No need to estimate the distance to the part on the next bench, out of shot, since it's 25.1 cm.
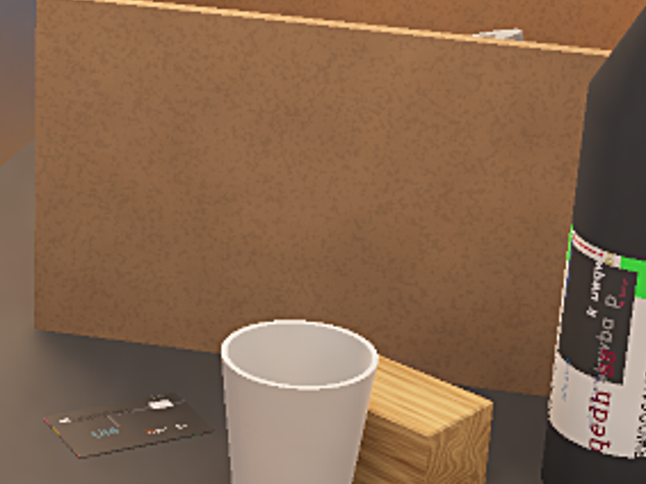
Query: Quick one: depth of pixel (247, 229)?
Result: Approx. 127.3 cm.
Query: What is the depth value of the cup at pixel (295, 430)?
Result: Approx. 105 cm.
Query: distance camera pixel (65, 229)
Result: Approx. 129.4 cm.
